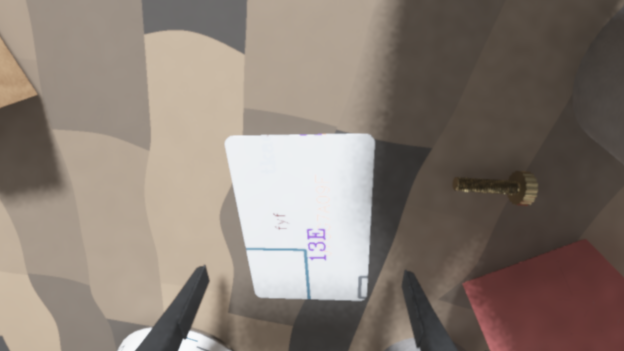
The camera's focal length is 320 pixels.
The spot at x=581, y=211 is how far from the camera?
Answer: Approximately 12 centimeters.
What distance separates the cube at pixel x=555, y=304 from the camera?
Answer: Approximately 11 centimeters.
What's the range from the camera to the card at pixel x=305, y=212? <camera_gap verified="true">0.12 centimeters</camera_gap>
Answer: 0.12 centimeters can't be right. It looks like about 13 centimeters.
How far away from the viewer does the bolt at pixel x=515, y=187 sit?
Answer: Approximately 11 centimeters.
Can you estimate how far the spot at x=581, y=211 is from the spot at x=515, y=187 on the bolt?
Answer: Approximately 4 centimeters.
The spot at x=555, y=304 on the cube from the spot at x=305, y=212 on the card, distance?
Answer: Approximately 10 centimeters.
